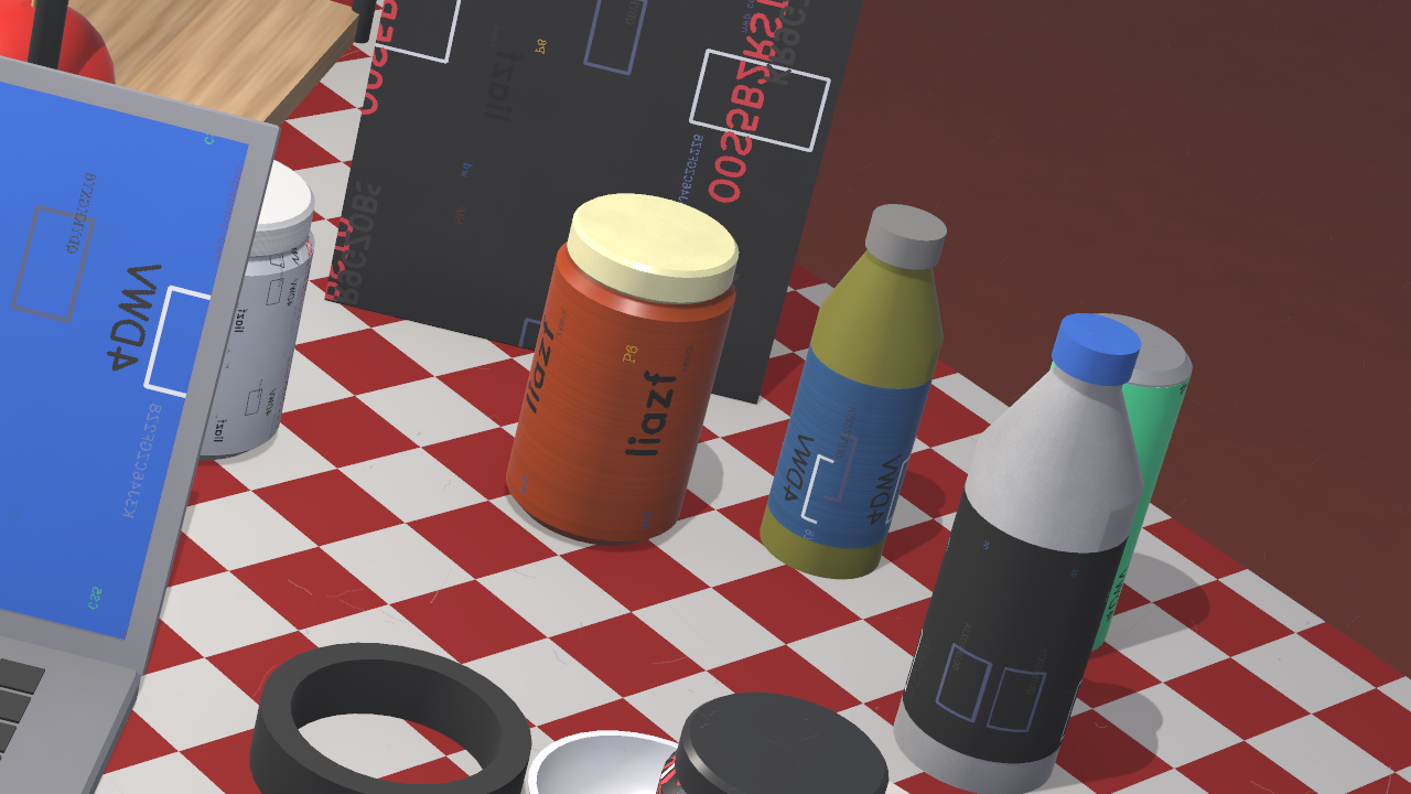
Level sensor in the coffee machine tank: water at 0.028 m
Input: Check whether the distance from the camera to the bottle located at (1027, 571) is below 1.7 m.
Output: yes
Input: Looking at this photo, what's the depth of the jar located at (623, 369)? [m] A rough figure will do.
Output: about 1.5 m
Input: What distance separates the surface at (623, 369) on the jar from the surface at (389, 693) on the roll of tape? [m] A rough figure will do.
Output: about 0.2 m
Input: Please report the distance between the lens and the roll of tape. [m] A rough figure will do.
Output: about 1.4 m
